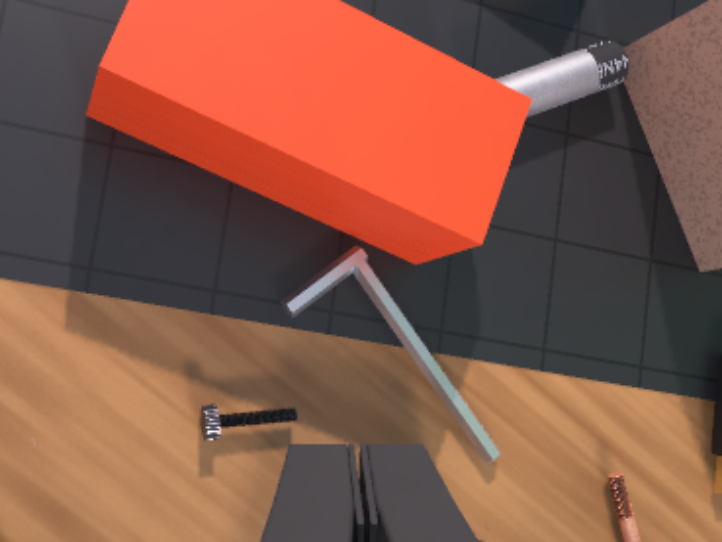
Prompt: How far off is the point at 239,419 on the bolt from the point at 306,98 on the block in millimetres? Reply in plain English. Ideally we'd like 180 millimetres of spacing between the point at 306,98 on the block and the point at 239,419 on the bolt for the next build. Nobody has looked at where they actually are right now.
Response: Close to 89 millimetres.

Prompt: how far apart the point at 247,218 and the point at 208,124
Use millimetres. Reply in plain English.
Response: It's about 46 millimetres.

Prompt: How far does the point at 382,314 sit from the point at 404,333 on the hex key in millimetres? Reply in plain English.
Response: Looks like 8 millimetres.

